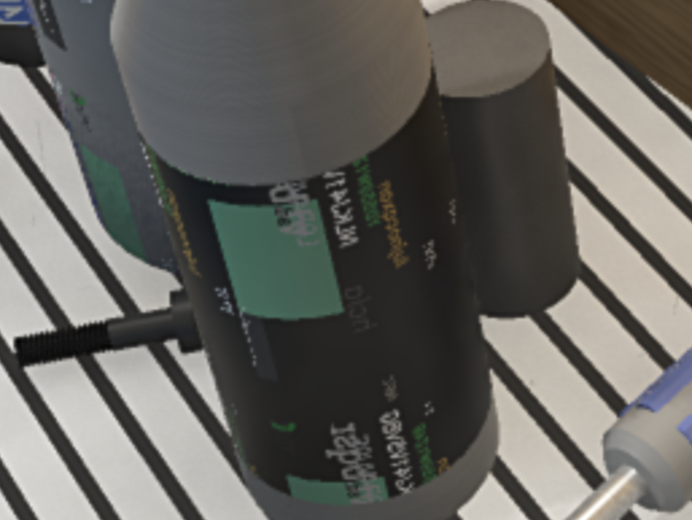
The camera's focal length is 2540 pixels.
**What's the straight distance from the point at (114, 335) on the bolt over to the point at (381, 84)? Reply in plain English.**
In the real scene, the point at (114, 335) on the bolt and the point at (381, 84) are separated by 148 mm, point to point.

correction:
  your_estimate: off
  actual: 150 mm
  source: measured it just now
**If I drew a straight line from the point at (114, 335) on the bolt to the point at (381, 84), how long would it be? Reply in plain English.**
Between the point at (114, 335) on the bolt and the point at (381, 84), the distance is 150 mm.

